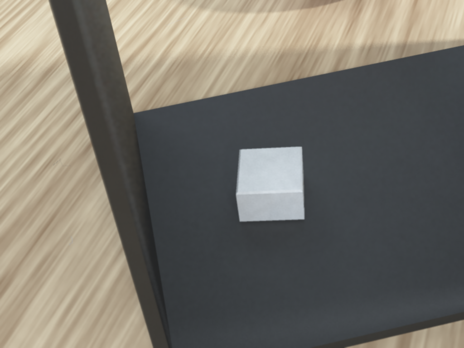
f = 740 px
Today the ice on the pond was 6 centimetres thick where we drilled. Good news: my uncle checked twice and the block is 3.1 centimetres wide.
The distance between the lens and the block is 34.8 centimetres.
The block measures 3.1 centimetres across.
